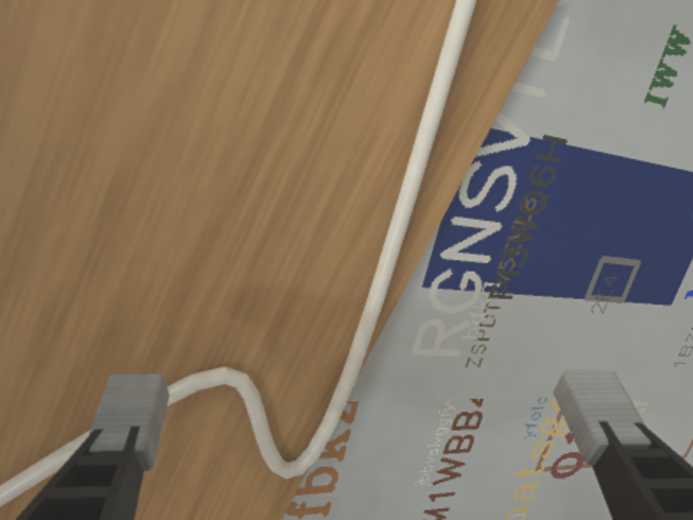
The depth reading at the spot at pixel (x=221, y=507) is 158 mm.
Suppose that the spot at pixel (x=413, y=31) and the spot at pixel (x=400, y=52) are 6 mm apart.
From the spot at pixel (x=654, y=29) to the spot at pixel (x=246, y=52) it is 126 mm.
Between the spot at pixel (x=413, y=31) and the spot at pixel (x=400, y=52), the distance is 6 mm.
